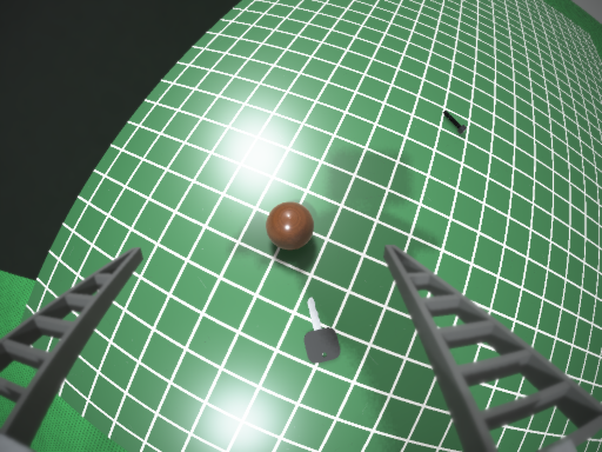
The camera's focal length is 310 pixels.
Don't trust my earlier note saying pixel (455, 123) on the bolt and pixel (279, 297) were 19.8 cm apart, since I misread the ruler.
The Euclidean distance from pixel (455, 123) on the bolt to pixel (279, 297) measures 27.2 cm.
